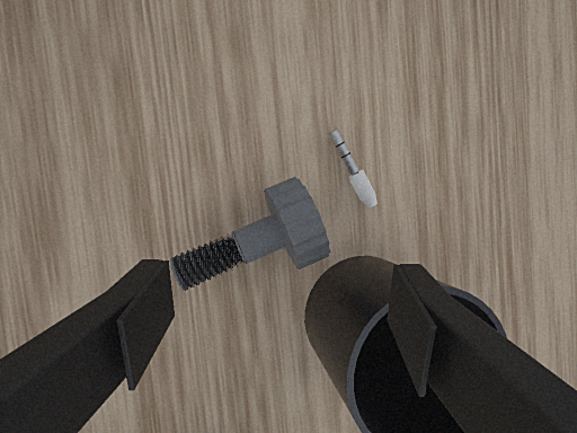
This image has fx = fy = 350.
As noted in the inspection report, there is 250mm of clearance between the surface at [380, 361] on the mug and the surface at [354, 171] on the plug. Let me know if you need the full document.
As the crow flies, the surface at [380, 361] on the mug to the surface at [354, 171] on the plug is 250mm.
